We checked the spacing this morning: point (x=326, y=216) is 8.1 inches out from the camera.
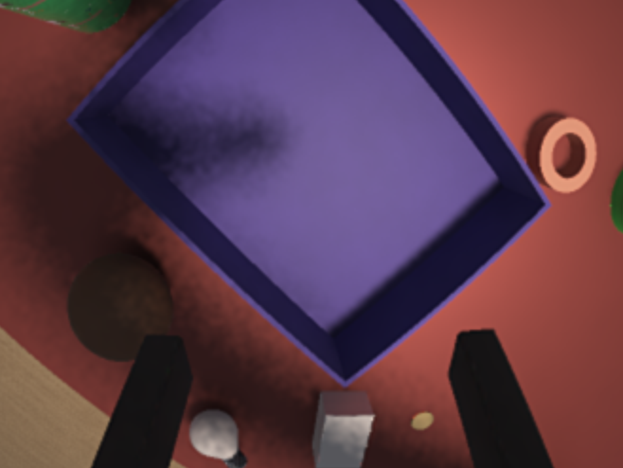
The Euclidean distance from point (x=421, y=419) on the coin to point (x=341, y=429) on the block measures 2.4 inches.
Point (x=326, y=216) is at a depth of 8.1 inches.
